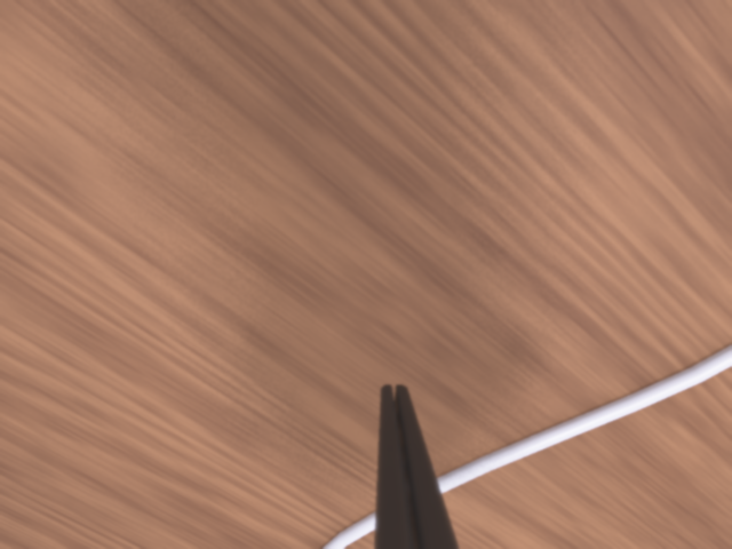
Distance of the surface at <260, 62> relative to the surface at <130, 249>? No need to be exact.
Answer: Just about 3 inches.
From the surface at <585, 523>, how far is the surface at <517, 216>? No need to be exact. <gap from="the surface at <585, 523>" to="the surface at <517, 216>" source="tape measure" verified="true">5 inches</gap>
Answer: Straight line: 5 inches.
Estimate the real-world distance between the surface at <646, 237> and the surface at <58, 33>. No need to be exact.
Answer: It comes to 6 inches.
